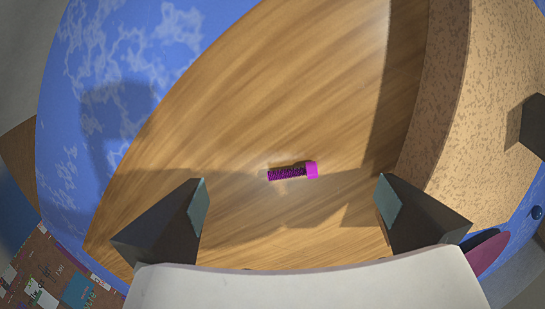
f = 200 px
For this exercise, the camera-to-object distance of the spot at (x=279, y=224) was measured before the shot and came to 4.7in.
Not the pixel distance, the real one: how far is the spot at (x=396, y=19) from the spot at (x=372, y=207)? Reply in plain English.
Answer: In the real scene, the spot at (x=396, y=19) and the spot at (x=372, y=207) are separated by 4in, point to point.
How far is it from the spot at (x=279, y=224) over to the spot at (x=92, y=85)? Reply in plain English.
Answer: Measured point to point, the spot at (x=279, y=224) and the spot at (x=92, y=85) are 5.6in apart.
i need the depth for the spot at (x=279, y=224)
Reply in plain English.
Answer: In camera coordinates, the spot at (x=279, y=224) has a depth of 4.7in.
